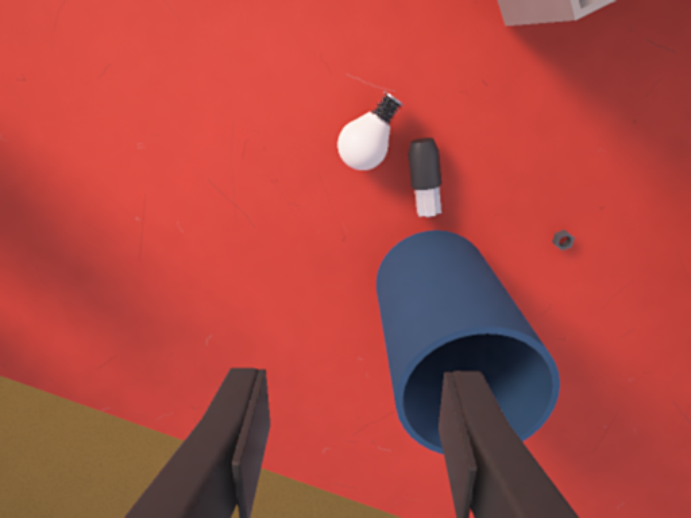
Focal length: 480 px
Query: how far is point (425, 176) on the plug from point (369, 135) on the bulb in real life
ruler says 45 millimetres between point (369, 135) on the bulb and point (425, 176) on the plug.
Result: 45 millimetres
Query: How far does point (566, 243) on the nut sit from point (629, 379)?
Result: Approx. 140 millimetres
